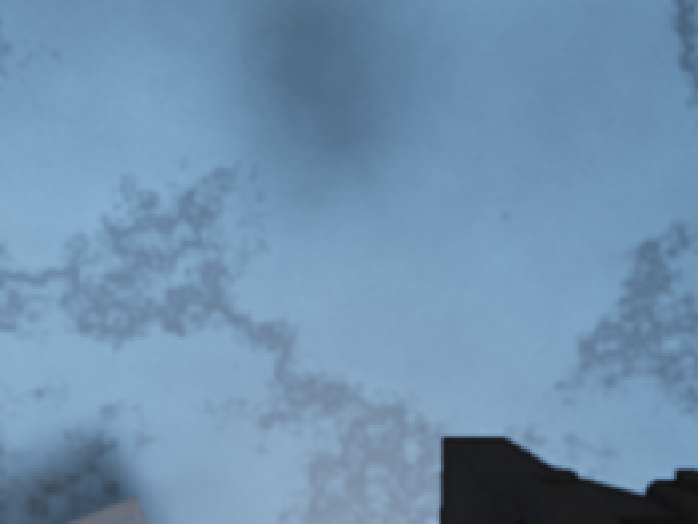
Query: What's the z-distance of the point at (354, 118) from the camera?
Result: Close to 212 mm.
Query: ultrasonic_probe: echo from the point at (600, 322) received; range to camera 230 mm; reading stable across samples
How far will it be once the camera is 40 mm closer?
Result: That comes to 190 mm.
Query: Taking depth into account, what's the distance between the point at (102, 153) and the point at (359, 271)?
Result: 63 mm
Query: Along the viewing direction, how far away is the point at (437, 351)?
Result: 226 mm from the camera.
